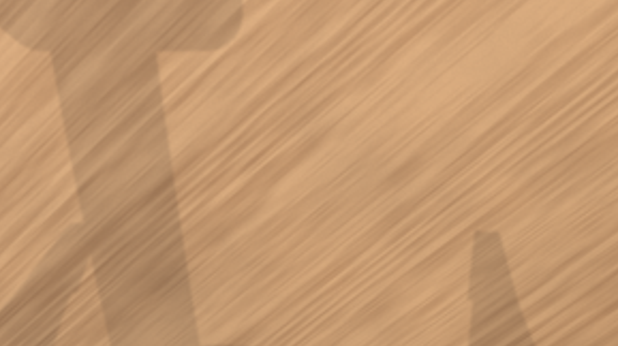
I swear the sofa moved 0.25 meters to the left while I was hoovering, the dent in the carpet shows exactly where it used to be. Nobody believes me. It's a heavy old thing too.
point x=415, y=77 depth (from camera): 0.37 meters
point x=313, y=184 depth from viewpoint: 0.39 meters
